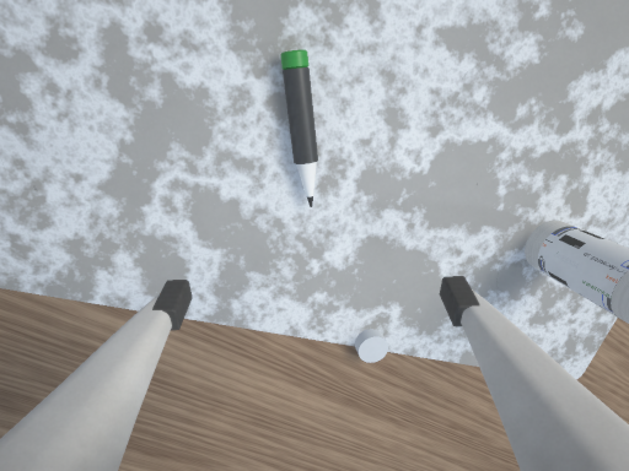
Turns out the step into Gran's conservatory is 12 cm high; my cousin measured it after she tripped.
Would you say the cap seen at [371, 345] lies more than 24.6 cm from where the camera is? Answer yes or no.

Yes.

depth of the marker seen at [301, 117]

23.1 cm.

